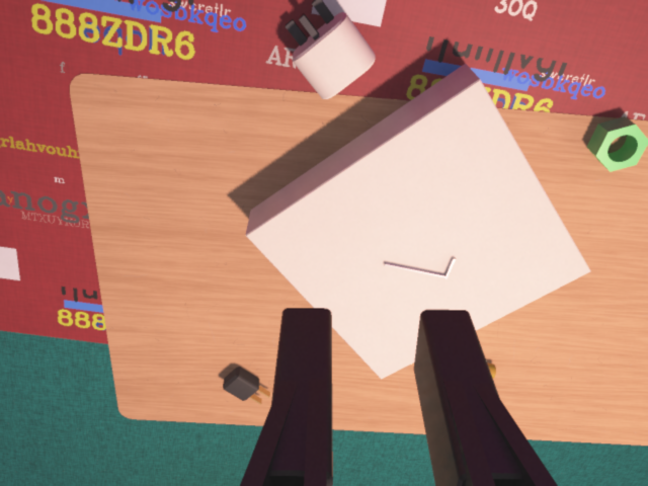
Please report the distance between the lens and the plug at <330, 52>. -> ~0.342 m
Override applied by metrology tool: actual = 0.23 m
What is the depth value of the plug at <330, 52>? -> 0.23 m
